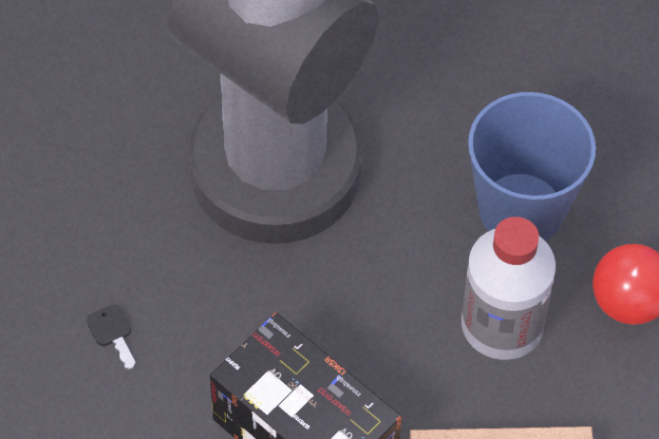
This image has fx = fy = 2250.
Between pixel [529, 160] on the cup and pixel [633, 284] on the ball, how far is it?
Around 0.14 metres.
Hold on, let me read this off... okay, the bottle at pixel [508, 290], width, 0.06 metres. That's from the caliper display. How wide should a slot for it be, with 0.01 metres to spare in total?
That would be 0.07 metres.
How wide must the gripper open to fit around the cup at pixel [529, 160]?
0.09 metres
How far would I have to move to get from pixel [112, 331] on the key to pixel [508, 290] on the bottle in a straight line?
0.3 metres
